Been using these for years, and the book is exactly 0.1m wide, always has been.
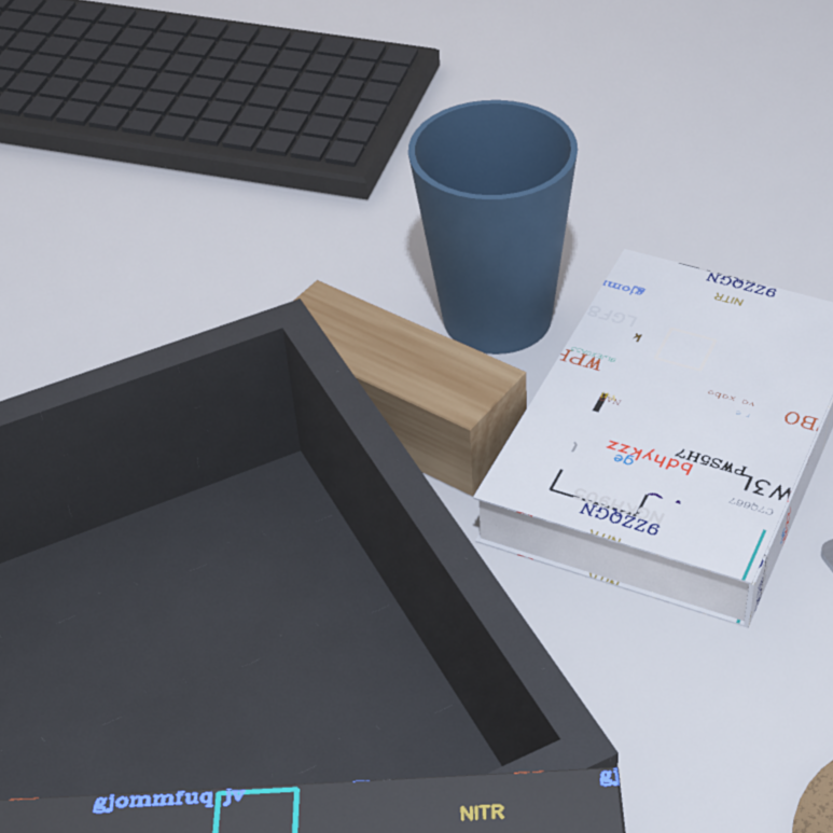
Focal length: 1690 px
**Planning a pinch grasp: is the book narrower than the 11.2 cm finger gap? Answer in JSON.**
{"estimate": true}

